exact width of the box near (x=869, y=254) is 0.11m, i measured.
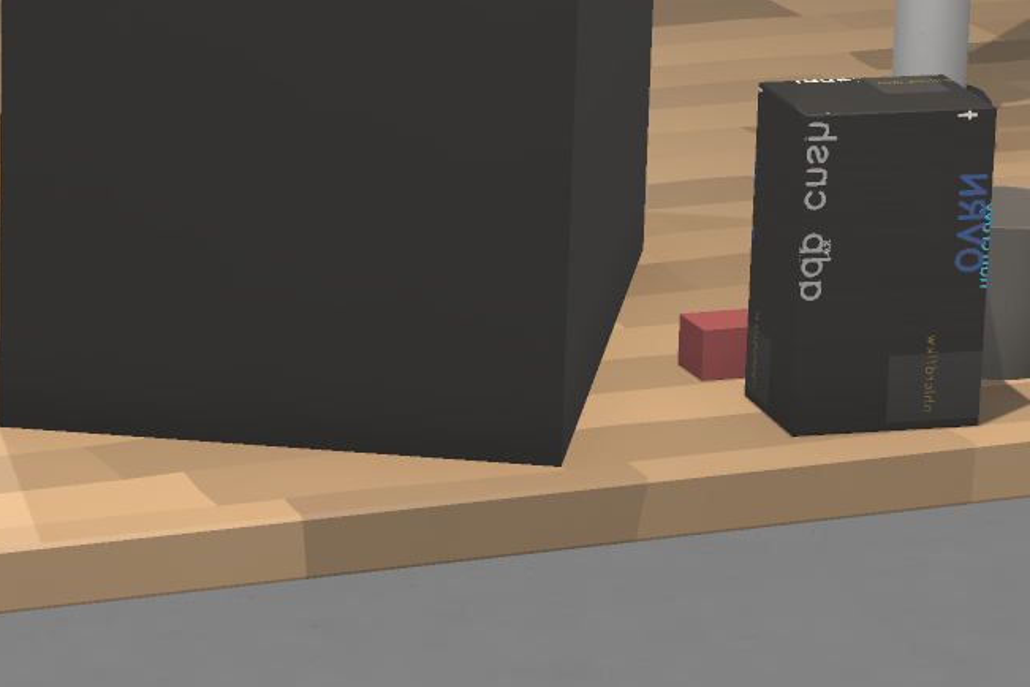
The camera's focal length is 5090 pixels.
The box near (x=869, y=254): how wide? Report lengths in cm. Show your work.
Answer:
True size = 11.0 cm (your figure)
No estimate is needed, so the answer is 11.0 cm.
